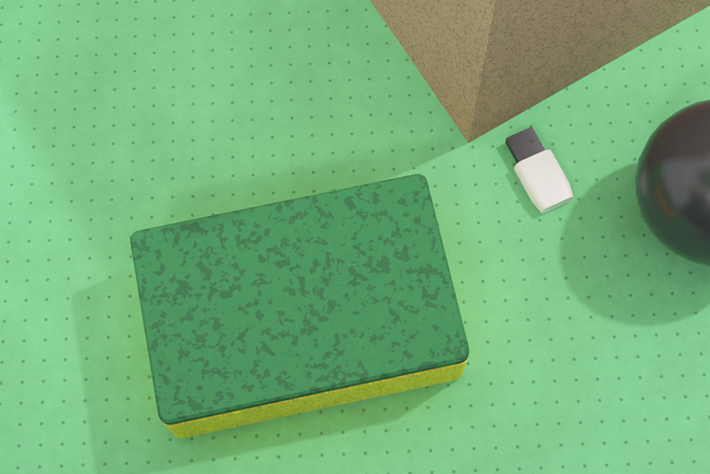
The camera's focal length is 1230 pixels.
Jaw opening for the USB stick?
17 millimetres
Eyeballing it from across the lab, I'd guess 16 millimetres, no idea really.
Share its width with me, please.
17 millimetres
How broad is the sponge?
79 millimetres
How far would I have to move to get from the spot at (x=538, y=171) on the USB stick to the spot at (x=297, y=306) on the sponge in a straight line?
117 millimetres
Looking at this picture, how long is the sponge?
113 millimetres
